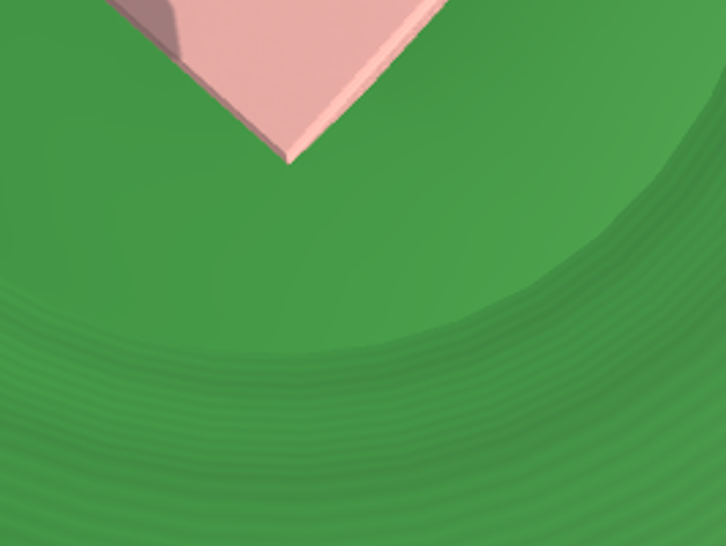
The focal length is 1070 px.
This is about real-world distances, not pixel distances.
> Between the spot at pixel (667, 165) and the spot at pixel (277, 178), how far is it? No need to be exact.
2 inches
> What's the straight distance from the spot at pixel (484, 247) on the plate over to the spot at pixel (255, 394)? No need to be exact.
2 inches
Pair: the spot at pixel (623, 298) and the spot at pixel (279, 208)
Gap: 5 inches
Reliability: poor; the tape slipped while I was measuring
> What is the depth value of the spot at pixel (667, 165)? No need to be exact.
6 inches
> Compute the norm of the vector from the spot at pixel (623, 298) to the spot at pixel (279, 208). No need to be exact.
2 inches
